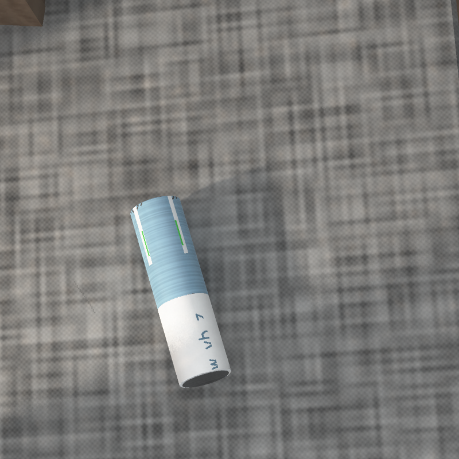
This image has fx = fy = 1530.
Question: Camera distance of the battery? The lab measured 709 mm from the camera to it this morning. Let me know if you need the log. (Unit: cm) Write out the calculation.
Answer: Distance: about 70.9 cm (as stated)
So the depth is 70.9 cm.
